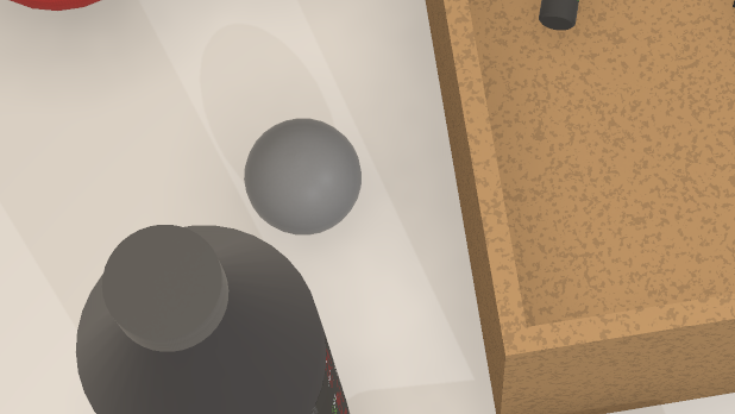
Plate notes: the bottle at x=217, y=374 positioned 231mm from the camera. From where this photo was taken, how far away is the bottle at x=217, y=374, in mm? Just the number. 231
